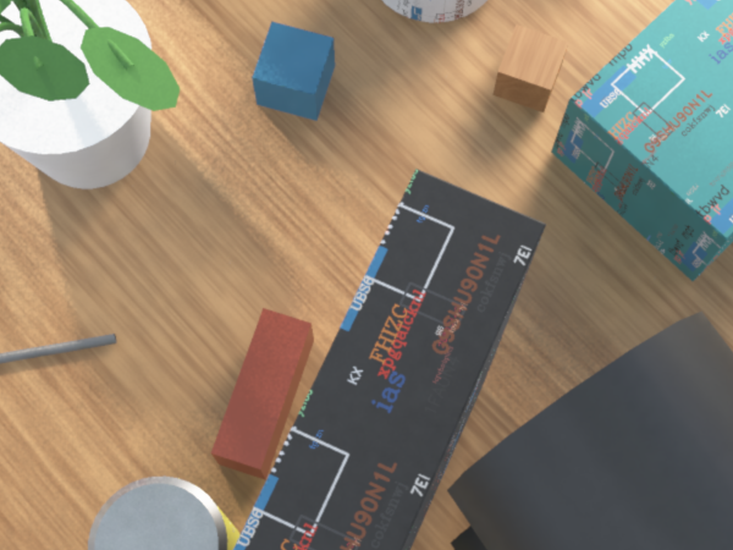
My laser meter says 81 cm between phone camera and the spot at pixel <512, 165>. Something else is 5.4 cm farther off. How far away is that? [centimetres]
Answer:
86.4
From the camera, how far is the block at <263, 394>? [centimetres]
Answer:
72.9
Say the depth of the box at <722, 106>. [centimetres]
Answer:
73.6
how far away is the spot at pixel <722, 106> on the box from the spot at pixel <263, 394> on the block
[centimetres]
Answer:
29.7
